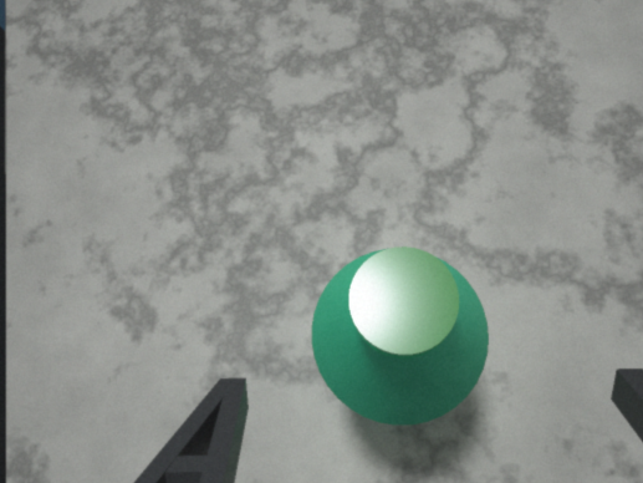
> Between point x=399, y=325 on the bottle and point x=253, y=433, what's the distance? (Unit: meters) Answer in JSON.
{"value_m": 0.238}
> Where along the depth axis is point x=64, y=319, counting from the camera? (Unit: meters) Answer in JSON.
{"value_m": 0.396}
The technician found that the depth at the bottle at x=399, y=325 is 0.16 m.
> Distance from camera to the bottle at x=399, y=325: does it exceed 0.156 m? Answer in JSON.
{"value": true}
